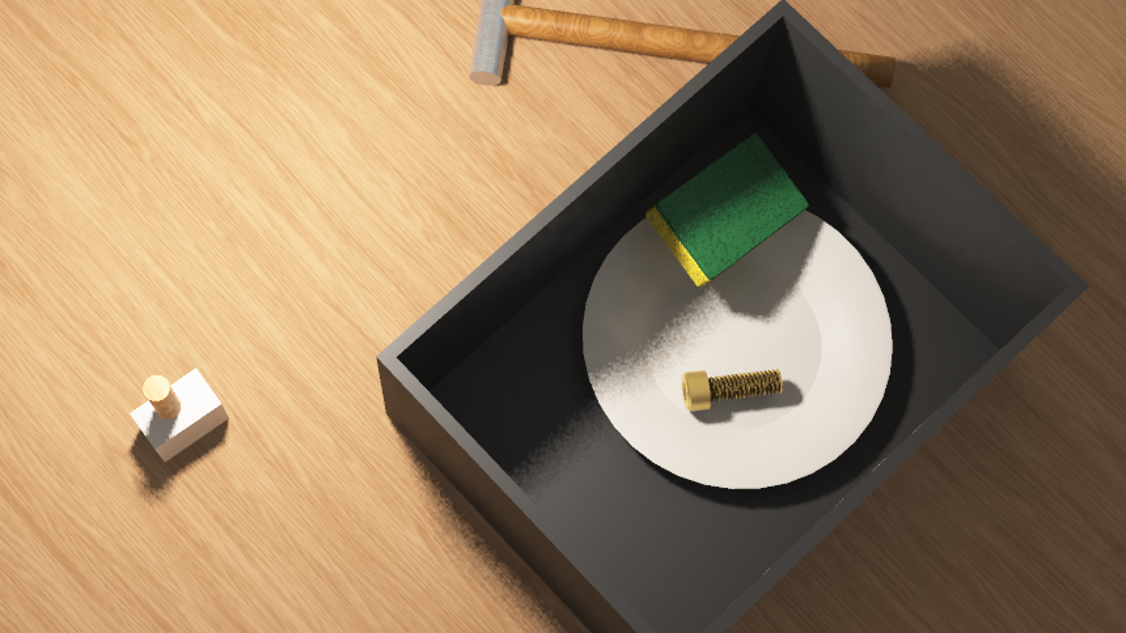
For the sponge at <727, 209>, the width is 0.07 m.
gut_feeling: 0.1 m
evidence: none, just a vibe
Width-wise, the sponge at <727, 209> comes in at 0.07 m.
